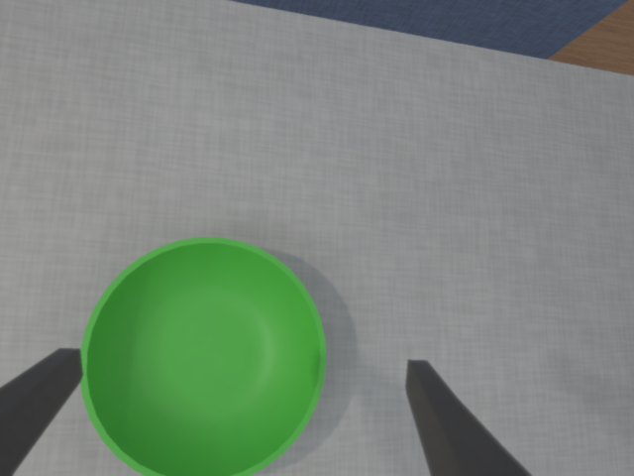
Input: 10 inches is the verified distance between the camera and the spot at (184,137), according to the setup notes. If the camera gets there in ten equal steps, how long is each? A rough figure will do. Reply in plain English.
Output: It works out to 1 inch.
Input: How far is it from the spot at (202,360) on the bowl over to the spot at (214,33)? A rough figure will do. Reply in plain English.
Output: I get 7 inches.
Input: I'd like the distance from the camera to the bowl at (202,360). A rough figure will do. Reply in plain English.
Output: That's 9 inches.
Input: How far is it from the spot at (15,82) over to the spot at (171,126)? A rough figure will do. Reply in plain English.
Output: I get 3 inches.
